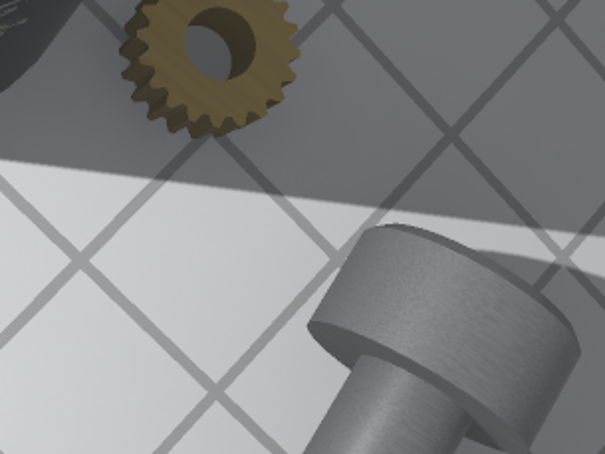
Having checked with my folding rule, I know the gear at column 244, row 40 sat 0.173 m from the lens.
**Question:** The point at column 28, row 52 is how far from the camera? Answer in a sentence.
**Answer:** Seen from the camera, the point at column 28, row 52 lies at a depth of 0.141 m.

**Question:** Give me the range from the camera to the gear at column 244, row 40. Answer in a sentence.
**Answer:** Along the camera's viewing axis, the gear at column 244, row 40 is 0.173 m out.

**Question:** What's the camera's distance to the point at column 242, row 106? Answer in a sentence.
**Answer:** Relative to the camera, the point at column 242, row 106 sits at a depth of 0.168 m.

